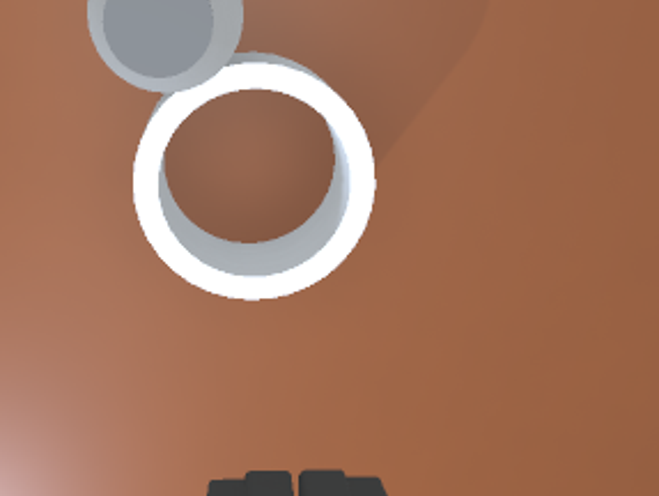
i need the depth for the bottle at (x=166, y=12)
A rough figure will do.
approx. 25 cm
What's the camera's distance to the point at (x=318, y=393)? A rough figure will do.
approx. 45 cm
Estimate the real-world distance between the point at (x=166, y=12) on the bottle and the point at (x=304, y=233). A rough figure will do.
approx. 17 cm
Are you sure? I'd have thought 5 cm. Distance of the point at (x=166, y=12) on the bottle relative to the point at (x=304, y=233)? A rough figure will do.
approx. 17 cm
